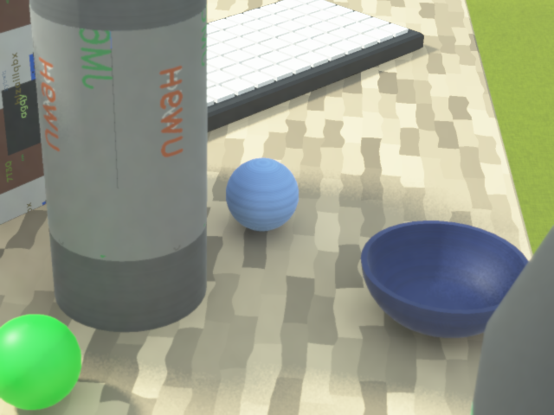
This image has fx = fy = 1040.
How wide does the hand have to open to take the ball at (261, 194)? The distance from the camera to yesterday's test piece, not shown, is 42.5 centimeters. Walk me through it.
Distance from the camera ~ 56.3 cm
Edge pixels: (226, 194), (298, 194)
Size in pixels = 298 - 226 = 72 px
Real size = distance from the camera * size in pixels / focal length = 56.3 * 72 / 1040 = 3.9 cm
